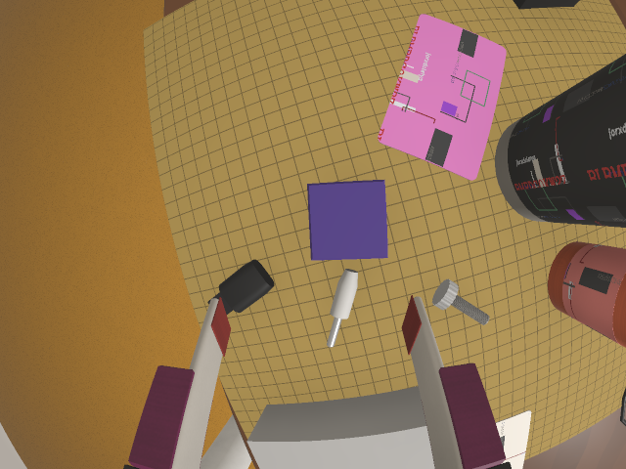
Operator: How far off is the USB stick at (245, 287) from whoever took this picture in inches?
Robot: 5.7 in.
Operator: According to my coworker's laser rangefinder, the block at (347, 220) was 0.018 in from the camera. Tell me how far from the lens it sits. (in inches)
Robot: I think there's been a mix-up: it looks like 4.5 in, not 0.018 in.
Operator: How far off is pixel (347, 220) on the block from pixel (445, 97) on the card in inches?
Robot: 3.4 in.
